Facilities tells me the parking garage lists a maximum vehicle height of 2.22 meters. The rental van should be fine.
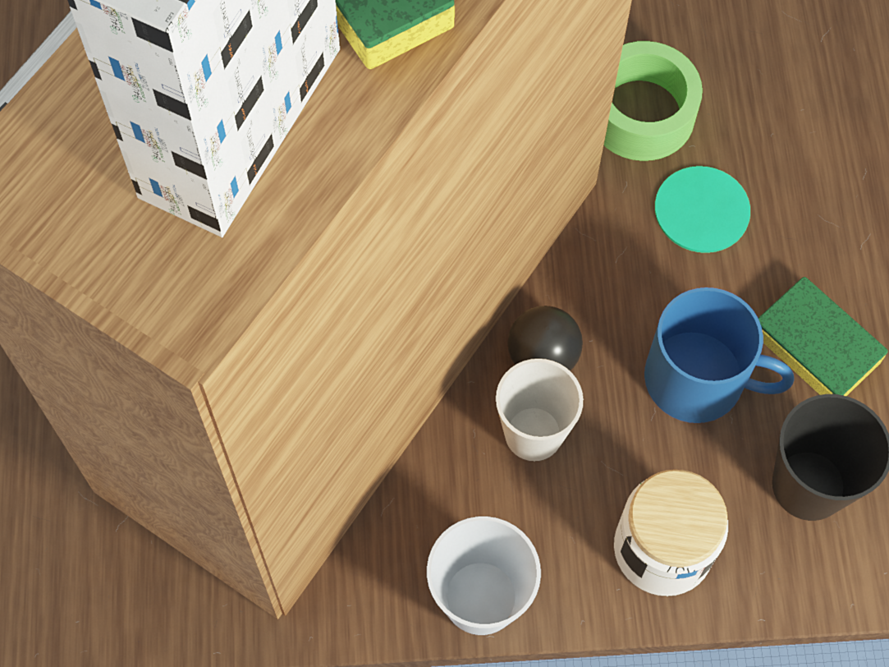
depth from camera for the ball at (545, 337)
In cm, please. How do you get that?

Real size ≈ 6.4 cm
Edge pixels: (509, 333), (582, 340)
Size in pixels = √((582 - 509)² + (340 - 333)²) = 73 px
Focal length ≈ 1610 px
Distance from the camera = focal length × real size / size in pixels = 1610 × 6.4 / 73 = 141.2 cm
